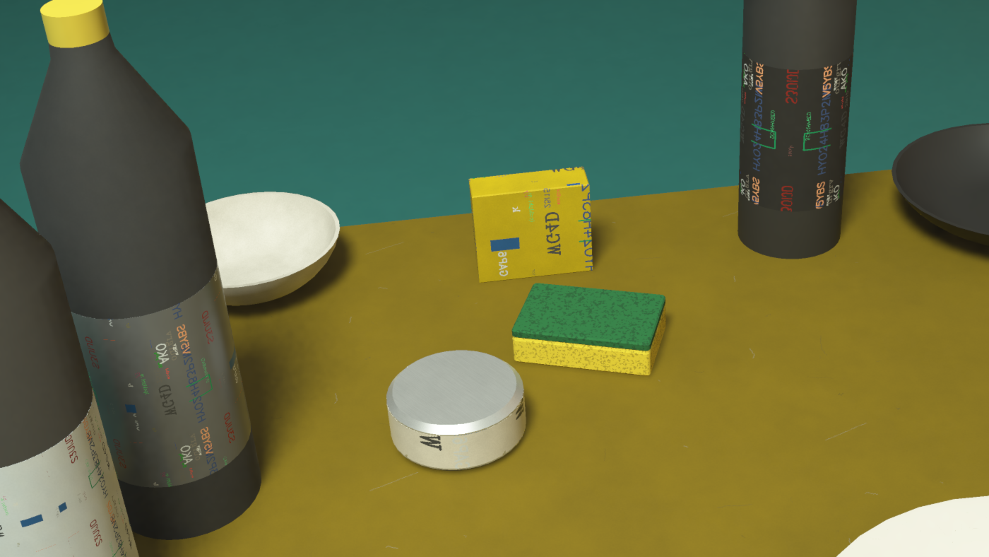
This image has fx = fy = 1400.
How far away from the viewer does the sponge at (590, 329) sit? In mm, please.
approx. 923 mm
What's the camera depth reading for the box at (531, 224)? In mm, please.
approx. 1008 mm
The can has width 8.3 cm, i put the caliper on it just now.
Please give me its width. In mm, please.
83 mm
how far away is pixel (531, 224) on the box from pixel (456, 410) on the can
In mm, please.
approx. 206 mm
